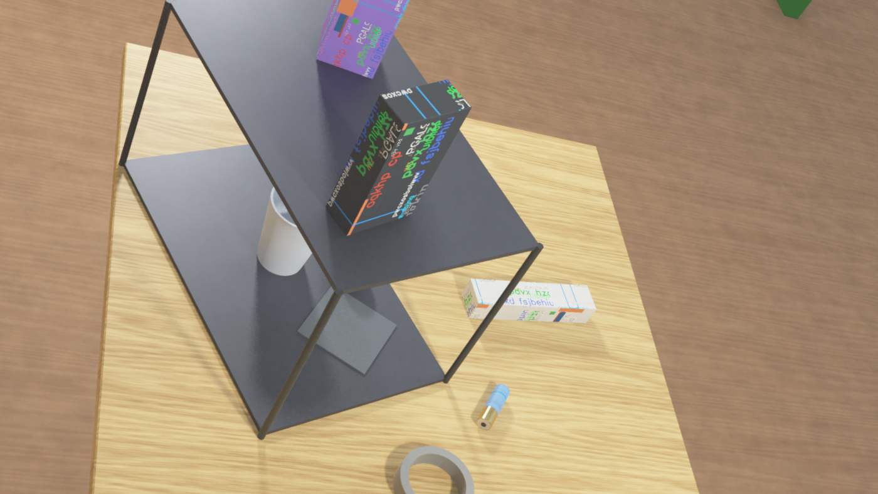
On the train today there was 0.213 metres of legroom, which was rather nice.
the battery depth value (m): 1.518
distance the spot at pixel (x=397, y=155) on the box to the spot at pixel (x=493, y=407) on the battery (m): 0.482
